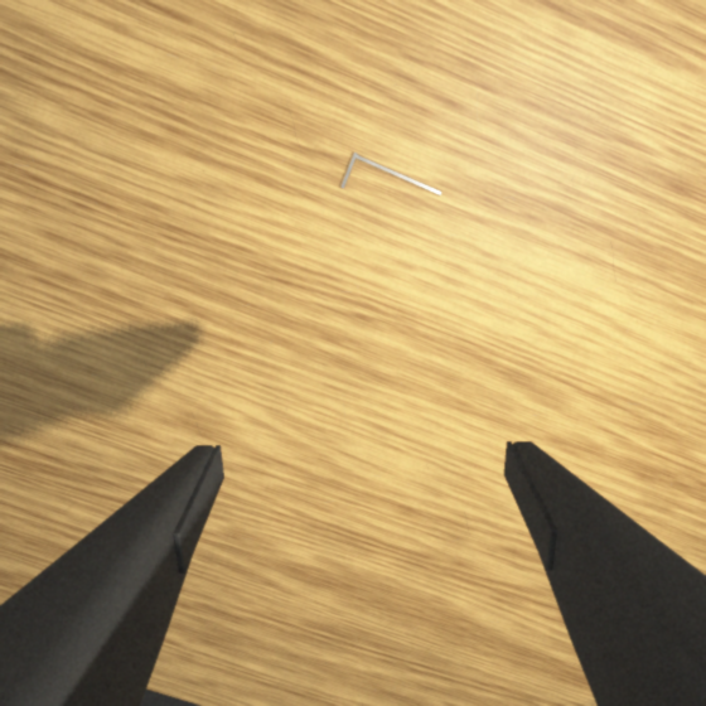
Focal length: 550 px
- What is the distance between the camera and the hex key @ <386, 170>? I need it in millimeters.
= 378
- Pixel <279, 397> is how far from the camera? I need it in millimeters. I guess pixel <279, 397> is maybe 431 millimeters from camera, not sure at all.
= 445
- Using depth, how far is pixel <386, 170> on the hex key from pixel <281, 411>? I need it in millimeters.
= 205
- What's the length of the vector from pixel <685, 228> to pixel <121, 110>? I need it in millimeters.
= 403
